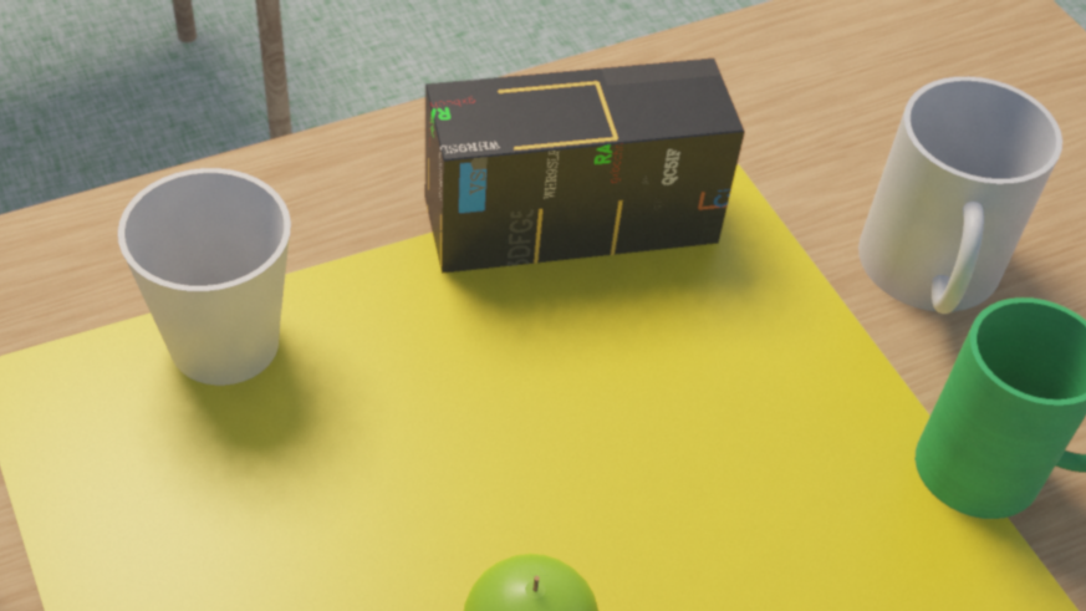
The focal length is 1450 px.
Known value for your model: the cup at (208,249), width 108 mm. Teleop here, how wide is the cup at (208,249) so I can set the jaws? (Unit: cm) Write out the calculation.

Real size ≈ 10.8 cm (as stated)
So the width is 10.8 cm.
